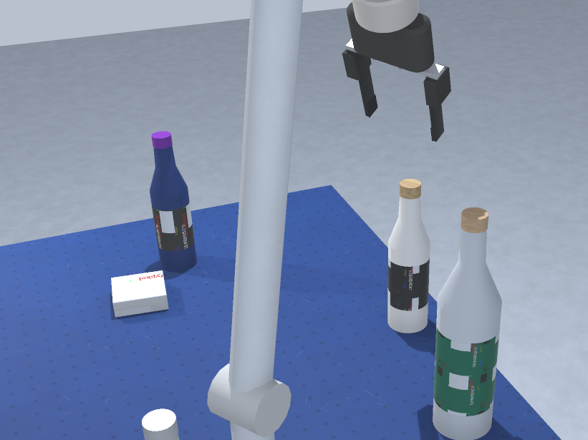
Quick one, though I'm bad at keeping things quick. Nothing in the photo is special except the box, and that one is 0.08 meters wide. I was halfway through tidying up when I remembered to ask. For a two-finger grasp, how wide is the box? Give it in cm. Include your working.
Physical size = 8.0 cm (as stated)
There's nothing to calculate: the width is 8.0 cm.
